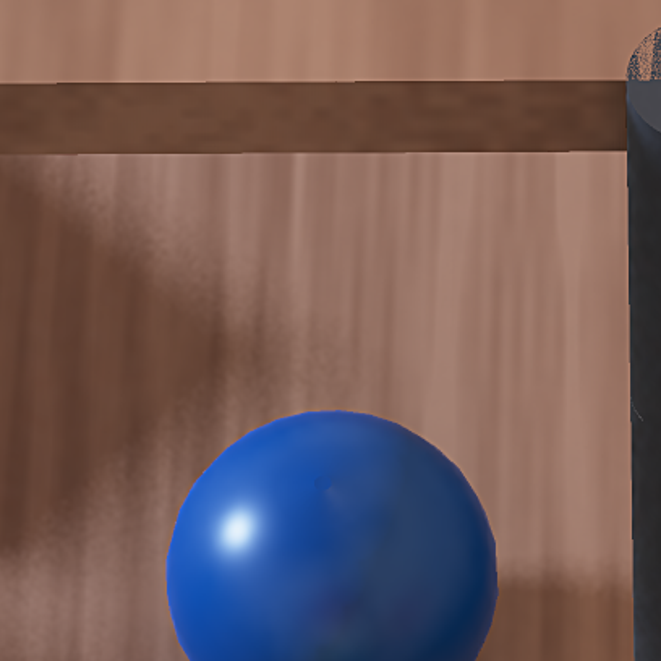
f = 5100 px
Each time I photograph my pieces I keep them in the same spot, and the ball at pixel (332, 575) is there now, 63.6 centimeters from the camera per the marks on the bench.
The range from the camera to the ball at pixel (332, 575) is 63.6 centimeters.
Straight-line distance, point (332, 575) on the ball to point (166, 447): 6.7 centimeters.
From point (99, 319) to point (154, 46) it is 31.4 centimeters.
